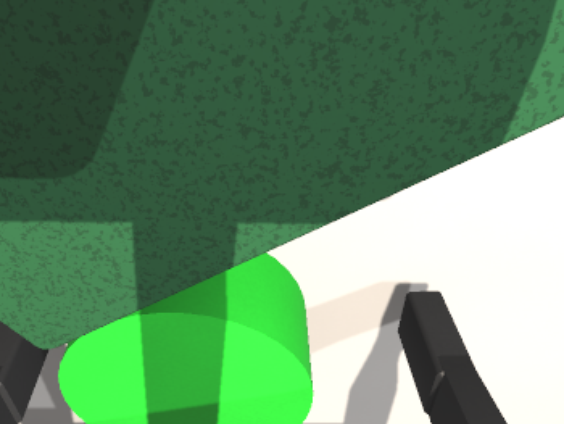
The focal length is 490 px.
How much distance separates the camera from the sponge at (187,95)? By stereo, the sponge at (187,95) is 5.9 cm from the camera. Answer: According to the information above, 5.9 cm.
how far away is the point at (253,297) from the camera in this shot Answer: Depth: 9.3 cm.
